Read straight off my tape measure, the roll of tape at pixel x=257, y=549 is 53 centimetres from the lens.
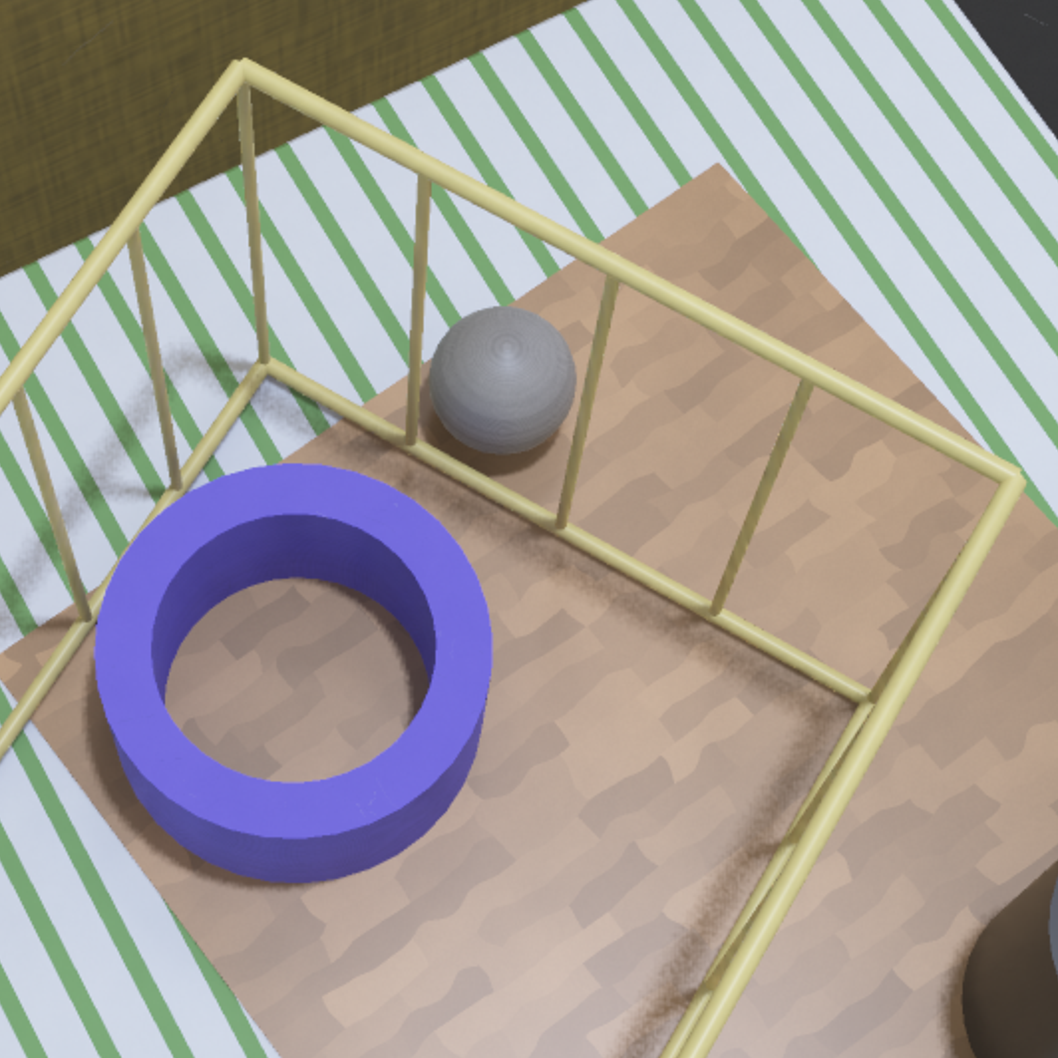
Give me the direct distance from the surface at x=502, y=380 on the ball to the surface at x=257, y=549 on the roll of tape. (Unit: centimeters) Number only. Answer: 6.7
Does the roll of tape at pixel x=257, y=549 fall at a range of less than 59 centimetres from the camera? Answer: yes
